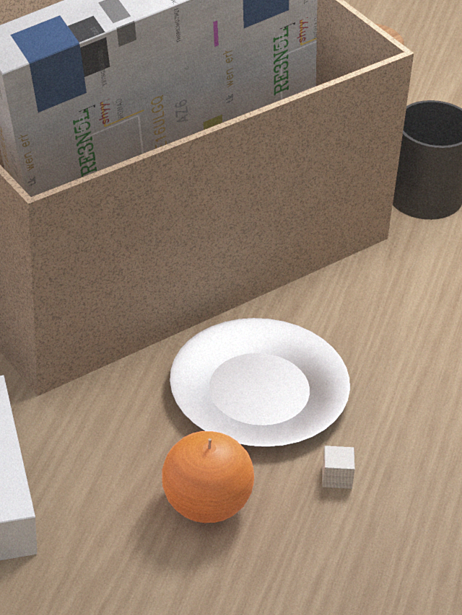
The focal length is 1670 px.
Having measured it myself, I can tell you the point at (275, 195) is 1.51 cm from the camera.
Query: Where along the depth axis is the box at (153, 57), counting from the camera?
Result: 1.4 m
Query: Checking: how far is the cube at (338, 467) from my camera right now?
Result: 1.4 m
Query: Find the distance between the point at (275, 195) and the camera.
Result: About 1.51 m, going by the photo. Is 1.51 cm a typo?
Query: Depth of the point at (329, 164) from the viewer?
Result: 1.53 m
